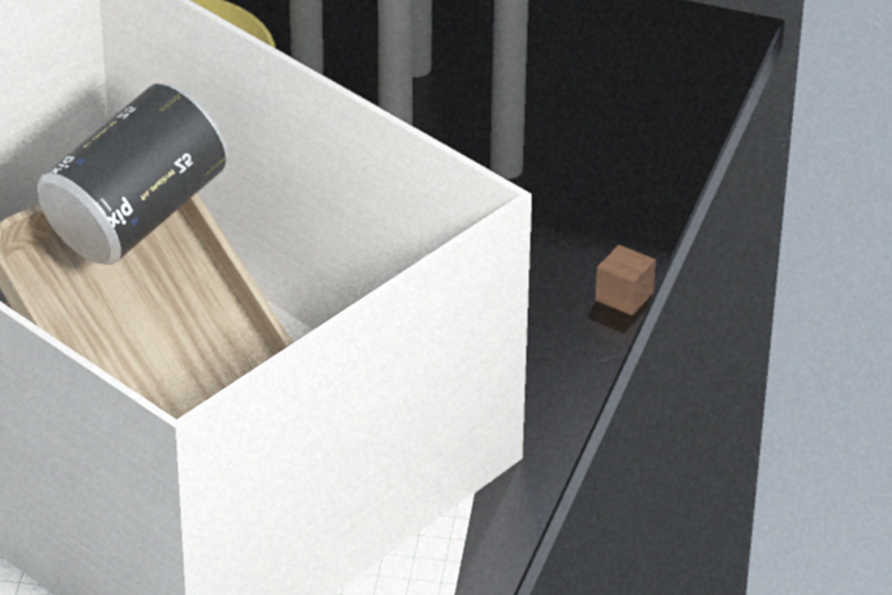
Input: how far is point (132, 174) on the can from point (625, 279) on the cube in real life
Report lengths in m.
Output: 0.37 meters
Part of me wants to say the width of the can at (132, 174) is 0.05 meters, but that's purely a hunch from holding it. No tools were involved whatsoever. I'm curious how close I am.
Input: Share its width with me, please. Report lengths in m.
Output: 0.07 meters
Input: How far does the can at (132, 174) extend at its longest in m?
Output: 0.13 meters
